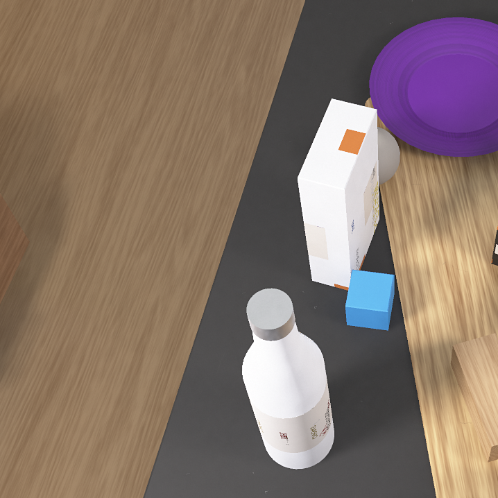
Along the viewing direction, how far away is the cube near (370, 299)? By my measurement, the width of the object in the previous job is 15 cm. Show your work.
Real size ~ 3.8 cm
Edge pixels: (348, 296), (392, 302)
Size in pixels = sqrt((392 - 348)**2 + (302 - 296)**2) = 44 px
Focal length ~ 1010 px
Depth = focal length * real size / size in pixels = 1010 * 3.8 / 44 = 87.2 cm
